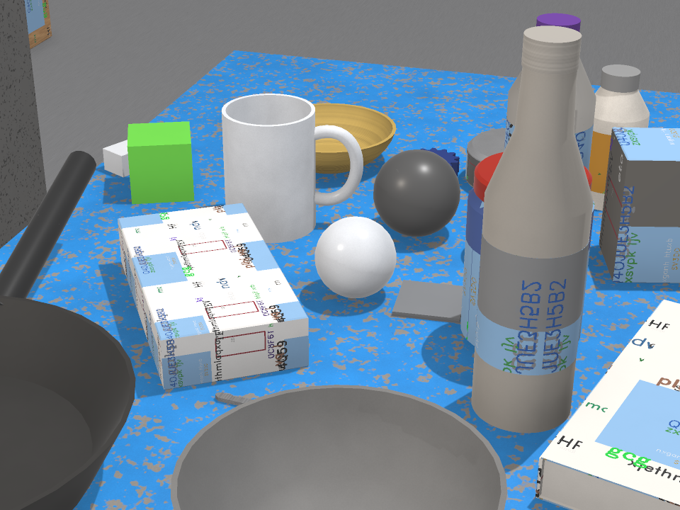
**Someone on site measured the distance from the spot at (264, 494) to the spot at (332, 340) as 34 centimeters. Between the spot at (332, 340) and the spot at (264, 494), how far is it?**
34 centimeters

